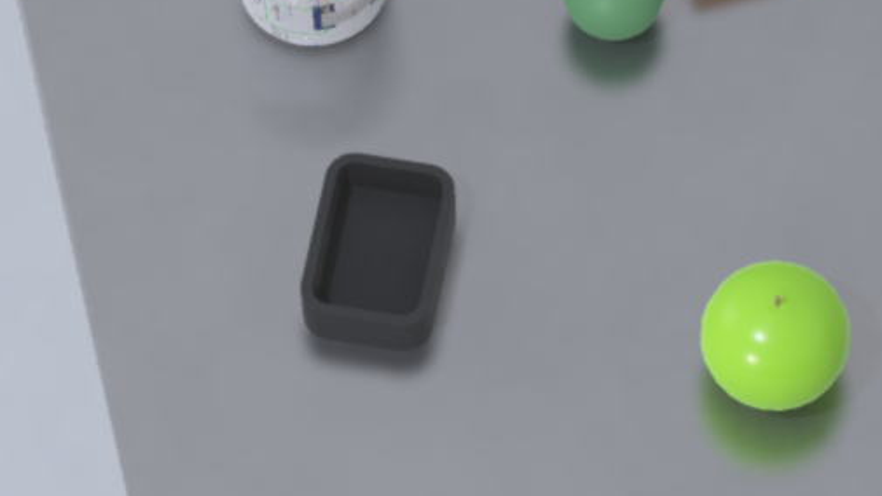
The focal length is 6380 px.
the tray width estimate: 0.08 m
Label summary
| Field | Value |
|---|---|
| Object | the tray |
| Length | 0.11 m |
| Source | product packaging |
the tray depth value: 3.63 m
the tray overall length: 0.11 m
